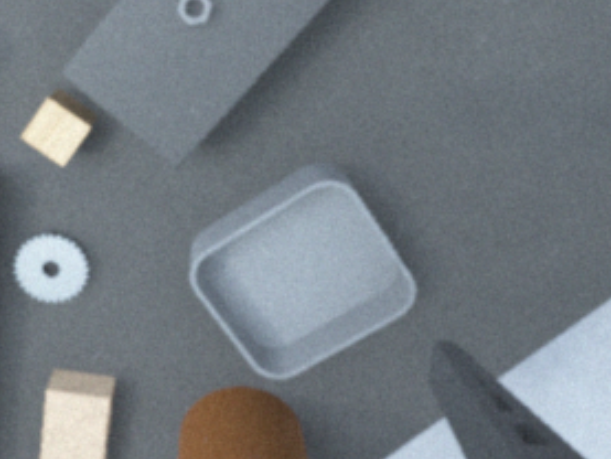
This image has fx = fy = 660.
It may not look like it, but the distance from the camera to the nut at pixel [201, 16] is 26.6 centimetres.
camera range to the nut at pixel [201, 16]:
26.6 centimetres
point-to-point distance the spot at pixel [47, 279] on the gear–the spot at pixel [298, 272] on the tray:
13.8 centimetres
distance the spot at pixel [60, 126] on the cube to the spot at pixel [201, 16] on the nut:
9.1 centimetres
